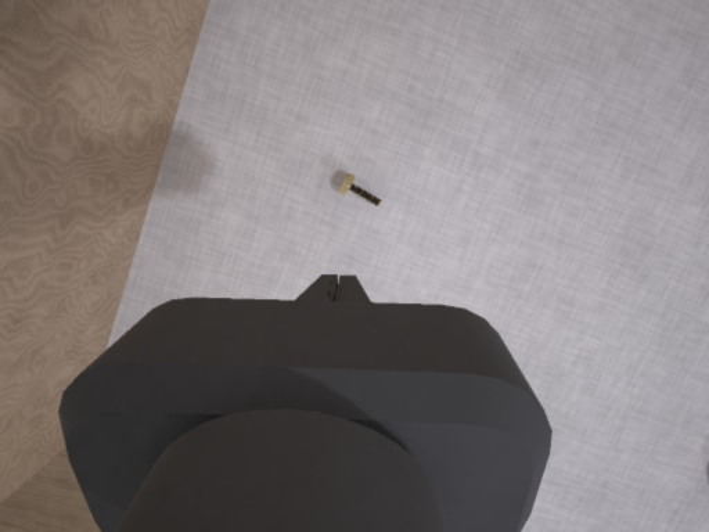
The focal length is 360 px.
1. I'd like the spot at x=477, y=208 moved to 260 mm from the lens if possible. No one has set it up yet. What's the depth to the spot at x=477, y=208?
I'd estimate 332 mm.
